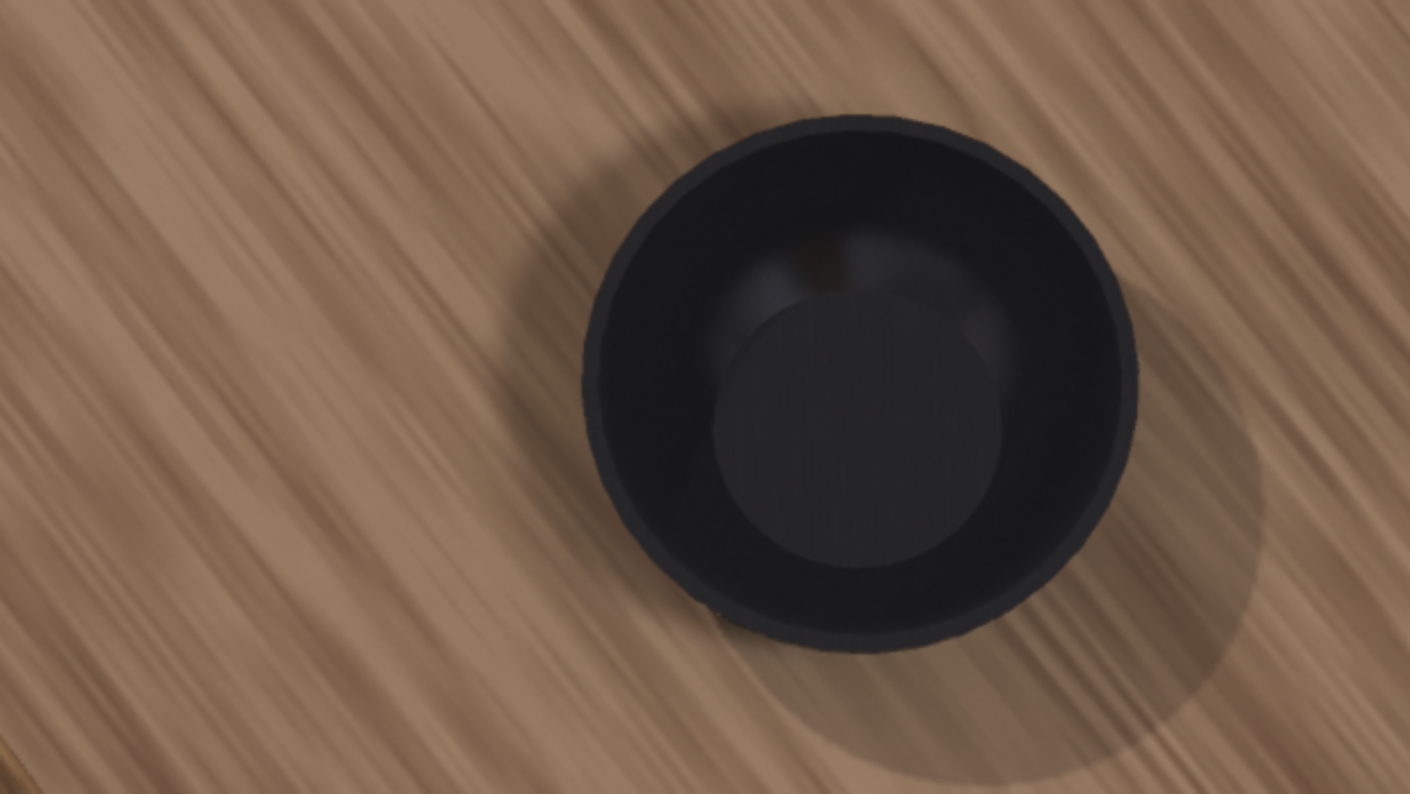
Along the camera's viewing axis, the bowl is 1.88 metres out.
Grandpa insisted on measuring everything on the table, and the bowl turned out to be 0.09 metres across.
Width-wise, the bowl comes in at 0.09 metres.
